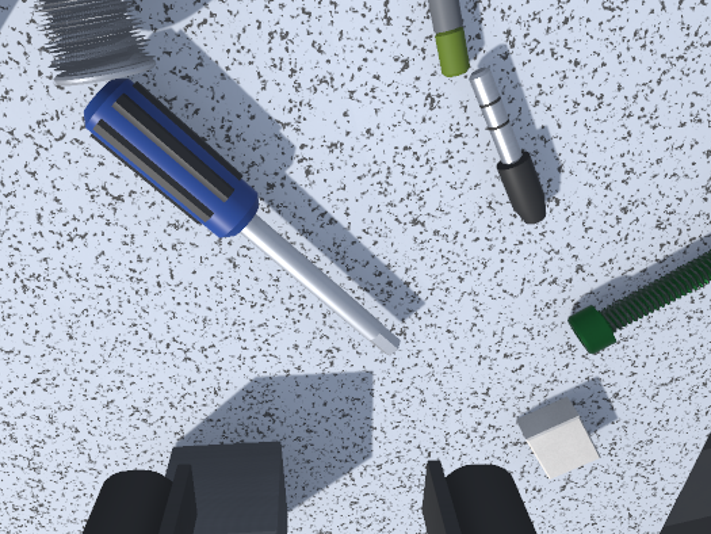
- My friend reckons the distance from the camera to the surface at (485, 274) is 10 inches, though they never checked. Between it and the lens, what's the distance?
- 7.9 inches
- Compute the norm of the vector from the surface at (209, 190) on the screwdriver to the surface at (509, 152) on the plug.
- 3.6 inches
